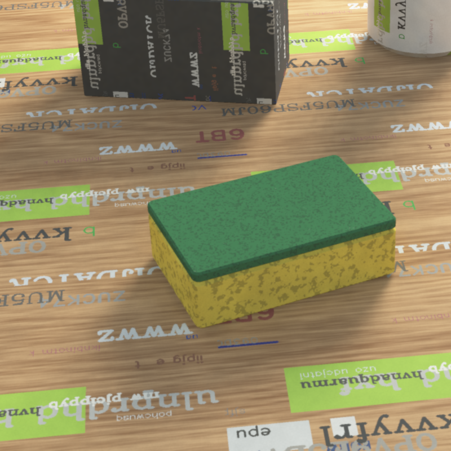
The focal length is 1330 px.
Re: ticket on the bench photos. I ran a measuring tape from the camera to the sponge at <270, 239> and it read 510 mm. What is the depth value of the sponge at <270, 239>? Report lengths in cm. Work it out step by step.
Depth ≈ 51.0 cm, as given
There's nothing to calculate: the depth is 51.0 cm.
